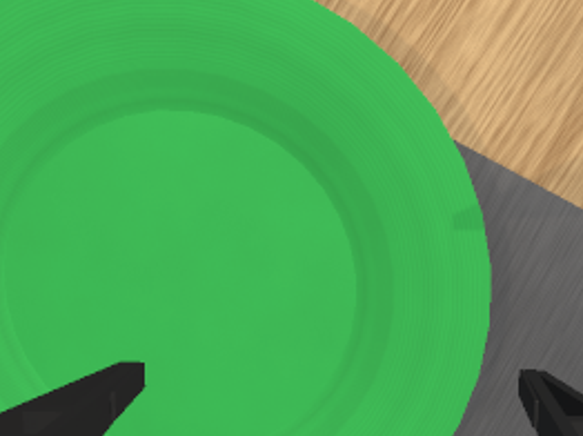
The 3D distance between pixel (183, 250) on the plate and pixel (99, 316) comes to 3.9 cm.
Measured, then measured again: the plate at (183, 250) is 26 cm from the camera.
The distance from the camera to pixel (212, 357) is 26.3 cm.
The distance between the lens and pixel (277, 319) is 25.8 cm.
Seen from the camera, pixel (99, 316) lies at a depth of 26.7 cm.
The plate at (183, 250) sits 26 cm from the camera.
